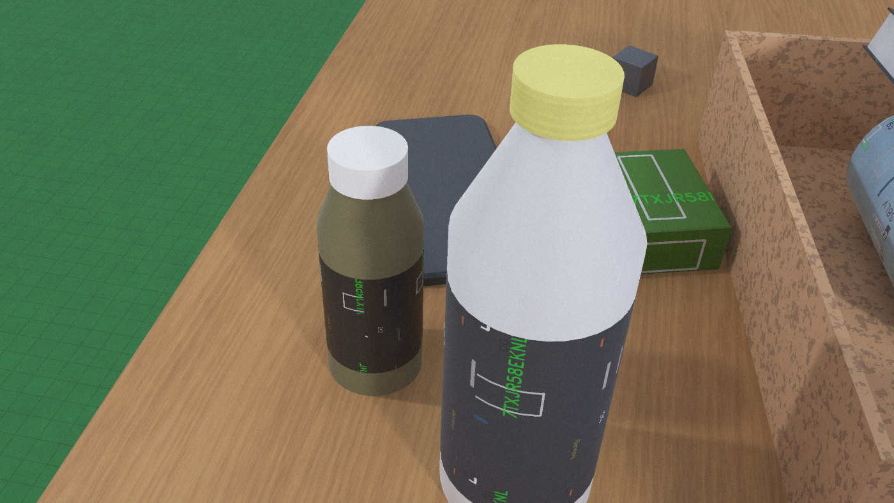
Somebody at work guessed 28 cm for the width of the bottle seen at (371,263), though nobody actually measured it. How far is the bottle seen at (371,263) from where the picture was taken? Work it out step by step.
Physical span ≈ 4.1 cm
Edges: (319, 260), (423, 260)
Span in pixels = 423 − 319 = 104 px
Focal length ≈ 860 px
Distance = focal length × physical span ÷ span in pixels = 860 × 4.1 ÷ 104 = 33.9 cm
